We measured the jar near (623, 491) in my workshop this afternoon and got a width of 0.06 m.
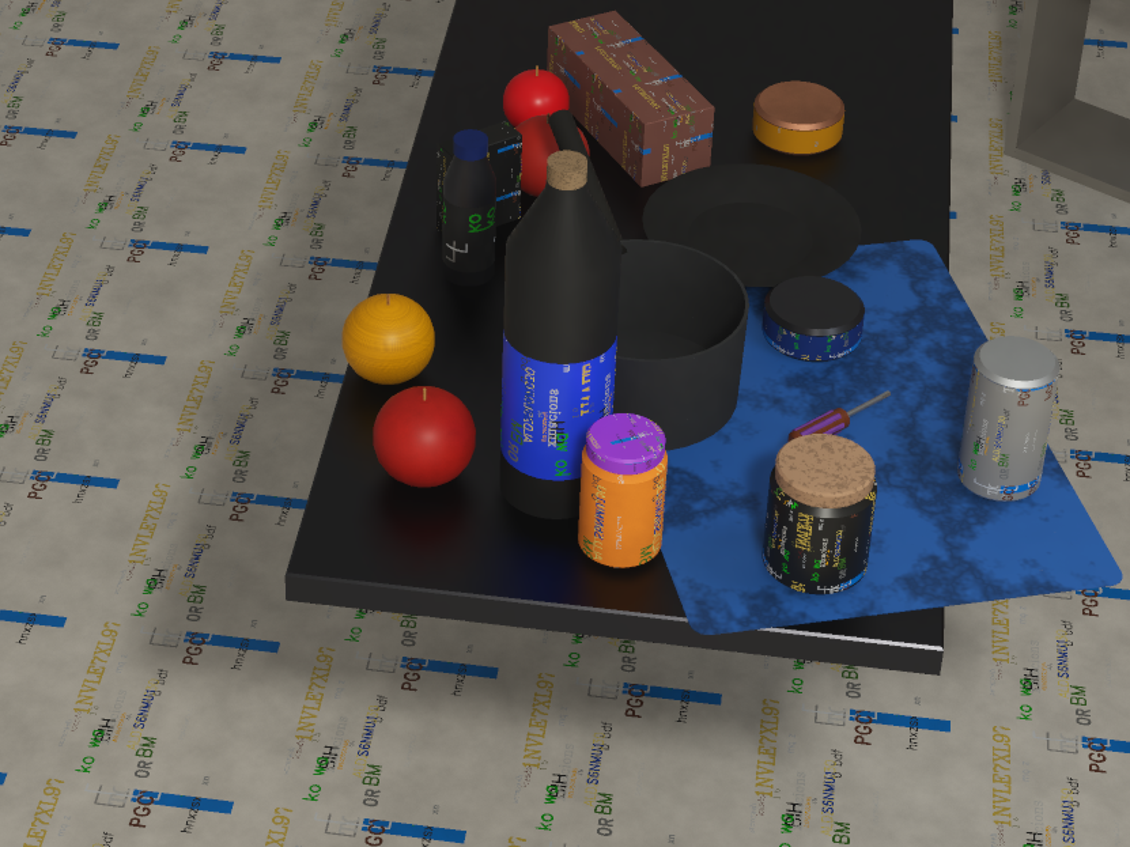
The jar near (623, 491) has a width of 0.06 m.
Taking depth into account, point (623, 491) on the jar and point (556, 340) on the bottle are 0.12 m apart.
